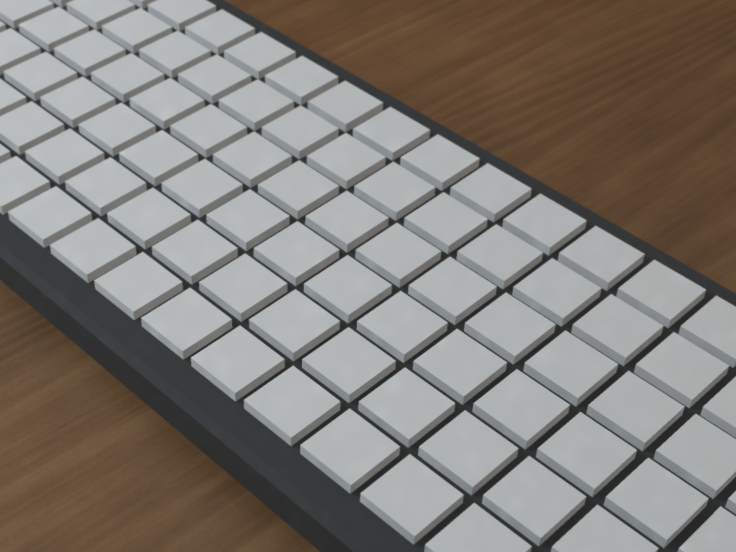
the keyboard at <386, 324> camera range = 12.8 in
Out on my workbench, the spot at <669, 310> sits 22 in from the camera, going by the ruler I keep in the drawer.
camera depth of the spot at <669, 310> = 22 in
